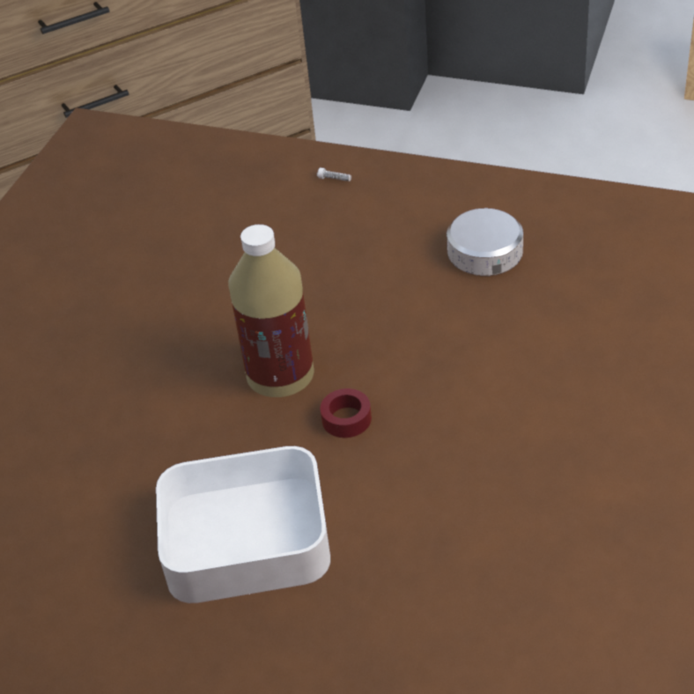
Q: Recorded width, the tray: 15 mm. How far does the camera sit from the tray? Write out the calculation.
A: 15 mm can't be right, so I'll go by the picture.
True span ≈ 15.0 cm
Endpoints: (158, 537), (323, 511)
Apparent span = √((323 - 158)² + (537 - 511)²) = 167 px
Focal length ≈ 1290 px
Depth = focal length × true span / apparent span = 1290 × 15.0 / 167 = 115.9 cm
